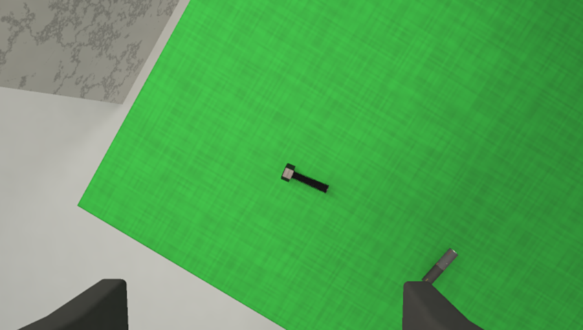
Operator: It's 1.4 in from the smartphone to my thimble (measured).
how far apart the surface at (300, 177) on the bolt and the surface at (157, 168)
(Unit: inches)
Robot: Roughly 5.9 in in a straight line.
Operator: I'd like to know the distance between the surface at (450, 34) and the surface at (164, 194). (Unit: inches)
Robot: Just about 13.1 in.
